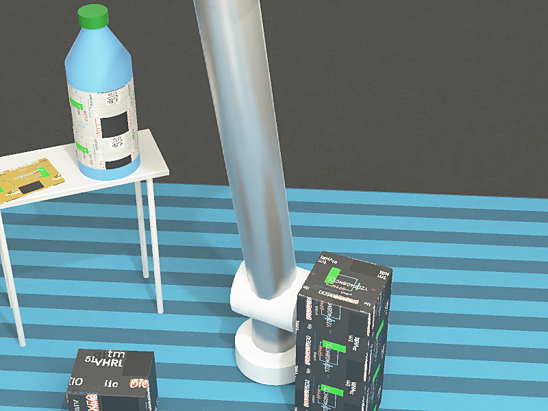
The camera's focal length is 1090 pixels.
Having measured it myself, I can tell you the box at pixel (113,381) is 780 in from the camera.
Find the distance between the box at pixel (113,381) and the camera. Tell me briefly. It looks closer to 44.8 in, so I'd double-check that 780 in.
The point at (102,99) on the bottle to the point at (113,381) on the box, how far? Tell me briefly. ~11.5 in
